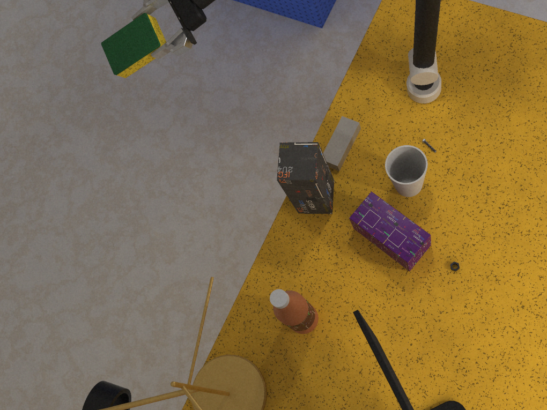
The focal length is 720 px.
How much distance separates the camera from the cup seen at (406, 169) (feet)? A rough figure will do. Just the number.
5
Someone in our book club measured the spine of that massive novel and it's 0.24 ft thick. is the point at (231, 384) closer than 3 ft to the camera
No
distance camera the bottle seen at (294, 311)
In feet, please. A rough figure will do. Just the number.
4
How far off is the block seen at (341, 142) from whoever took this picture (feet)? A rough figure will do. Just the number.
5
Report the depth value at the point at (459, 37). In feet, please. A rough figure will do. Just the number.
5
